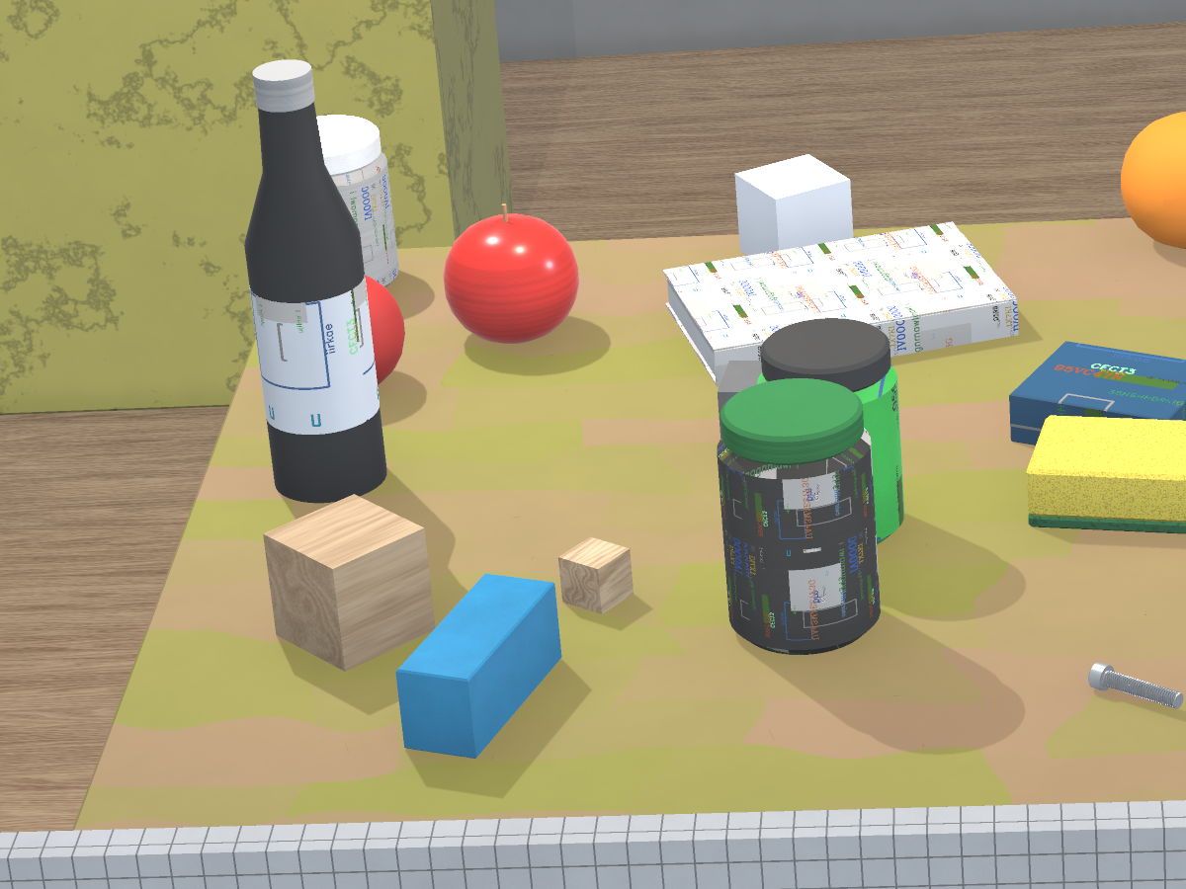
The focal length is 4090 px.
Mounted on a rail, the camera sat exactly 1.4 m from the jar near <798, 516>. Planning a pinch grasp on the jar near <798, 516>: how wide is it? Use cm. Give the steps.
Distance = 140.0 cm (given)
Edges: (721, 521), (873, 512)
Span in pixels = √((873 − 721)² + (521 − 512)²) = 152 px
Actual span = distance × span in pixels ÷ focal length = 140.0 × 152 ÷ 4090 = 5.2 cm
